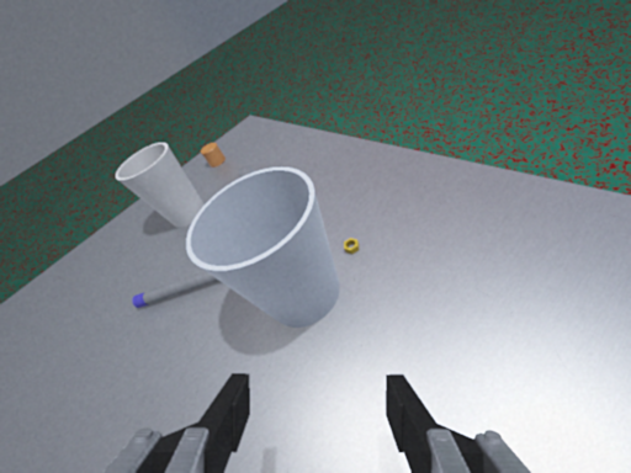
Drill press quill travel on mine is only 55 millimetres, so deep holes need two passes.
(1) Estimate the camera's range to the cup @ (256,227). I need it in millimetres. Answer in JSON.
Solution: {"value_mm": 263}
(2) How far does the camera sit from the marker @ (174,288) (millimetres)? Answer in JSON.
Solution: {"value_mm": 322}
